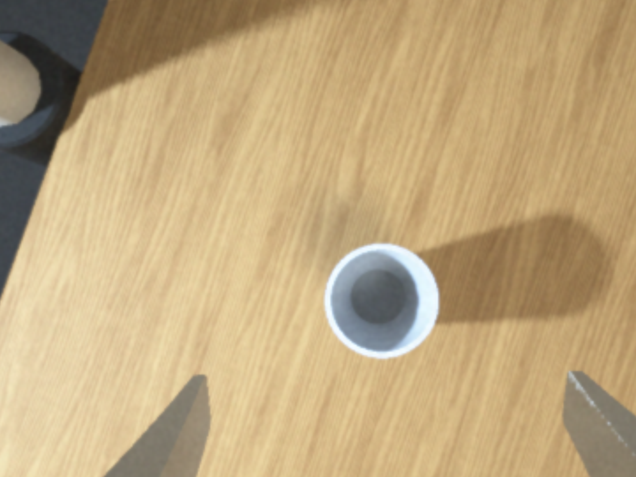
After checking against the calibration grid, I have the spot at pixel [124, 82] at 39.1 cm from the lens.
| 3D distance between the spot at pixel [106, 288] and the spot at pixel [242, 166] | 10.8 cm |
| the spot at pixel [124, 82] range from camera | 39.1 cm |
